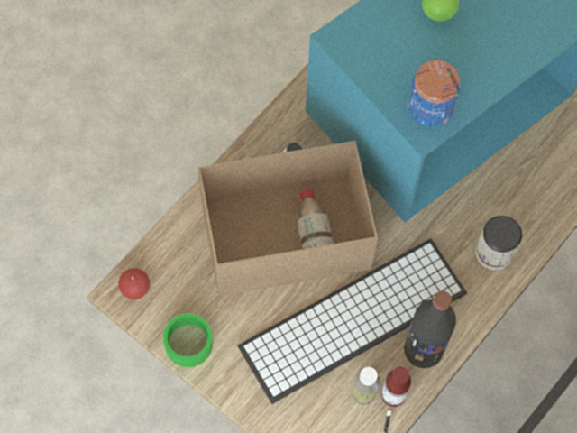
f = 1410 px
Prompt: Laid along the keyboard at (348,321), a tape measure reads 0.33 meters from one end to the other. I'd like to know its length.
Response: 0.33 meters end to end.

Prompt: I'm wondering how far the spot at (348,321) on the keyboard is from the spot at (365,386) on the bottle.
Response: Straight line: 0.14 meters.

